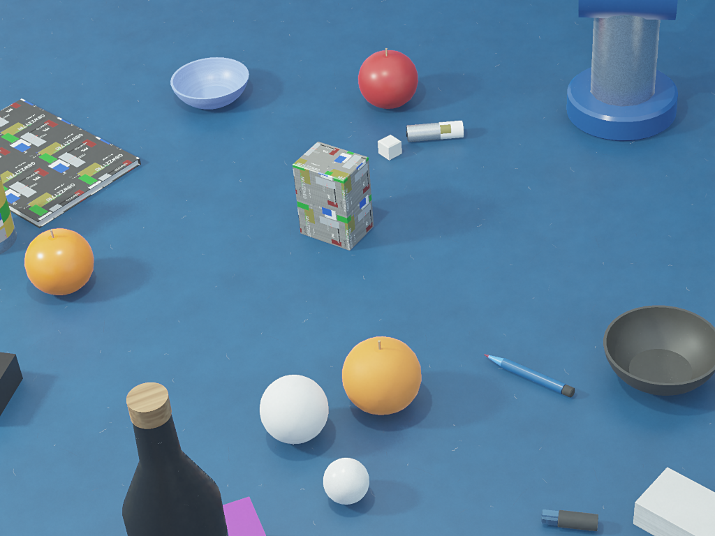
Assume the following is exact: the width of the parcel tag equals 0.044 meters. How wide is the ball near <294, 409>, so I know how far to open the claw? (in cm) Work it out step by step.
Distance ≈ 133.7 cm
Edges: (269, 433), (318, 385)
Apparent size = √((318 − 269)² + (433 − 385)²) = 69 px
Focal length ≈ 1400 px
Physical size = distance × apparent size ÷ focal length = 133.7 × 69 ÷ 1400 = 6.6 cm
